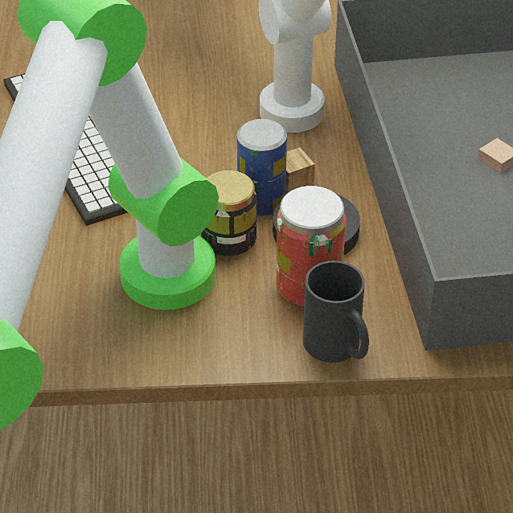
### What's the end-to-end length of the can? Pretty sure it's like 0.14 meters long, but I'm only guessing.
~0.13 meters

